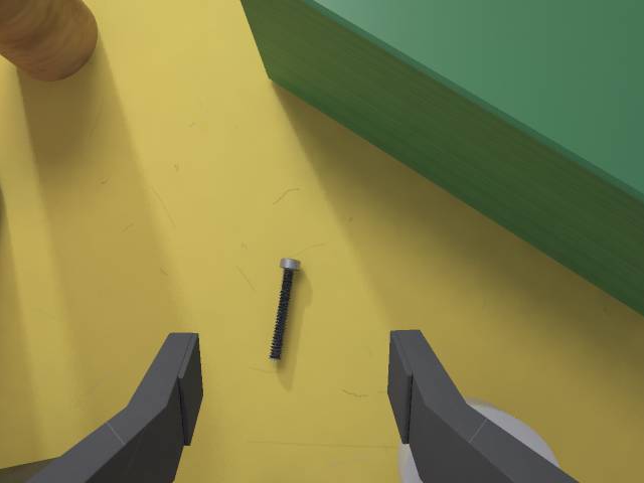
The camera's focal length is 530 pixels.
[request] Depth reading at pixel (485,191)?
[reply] ~7in
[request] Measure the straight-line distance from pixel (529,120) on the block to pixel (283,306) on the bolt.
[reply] ~4.2in
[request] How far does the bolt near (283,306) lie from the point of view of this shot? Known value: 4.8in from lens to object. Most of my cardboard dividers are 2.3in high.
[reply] 4.8in
